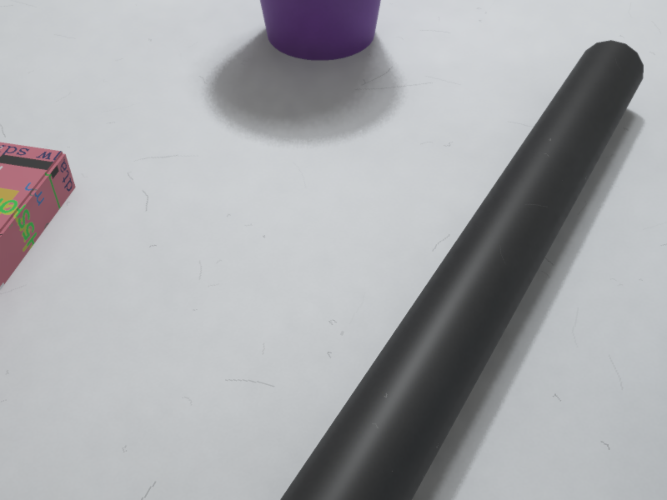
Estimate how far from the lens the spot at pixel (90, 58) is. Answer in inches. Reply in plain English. The spot at pixel (90, 58) is at a depth of 13.3 inches.
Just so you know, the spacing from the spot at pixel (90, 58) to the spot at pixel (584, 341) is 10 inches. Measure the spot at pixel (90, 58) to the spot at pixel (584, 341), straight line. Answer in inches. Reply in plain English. The Euclidean distance from the spot at pixel (90, 58) to the spot at pixel (584, 341) measures 10 inches.
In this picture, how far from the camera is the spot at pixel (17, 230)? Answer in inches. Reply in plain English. The z-distance from the camera to the spot at pixel (17, 230) is 10.2 inches.
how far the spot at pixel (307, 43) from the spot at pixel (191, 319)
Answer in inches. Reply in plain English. Measured point to point, the spot at pixel (307, 43) and the spot at pixel (191, 319) are 6.3 inches apart.
